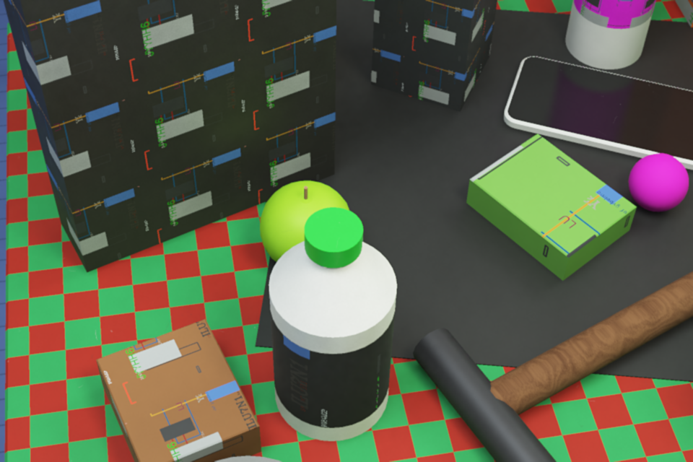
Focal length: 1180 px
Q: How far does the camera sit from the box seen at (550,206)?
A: ~78.5 cm
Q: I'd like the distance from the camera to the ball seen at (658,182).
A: ~78.8 cm
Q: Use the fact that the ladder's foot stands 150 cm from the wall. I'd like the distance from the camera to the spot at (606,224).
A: ~77.5 cm
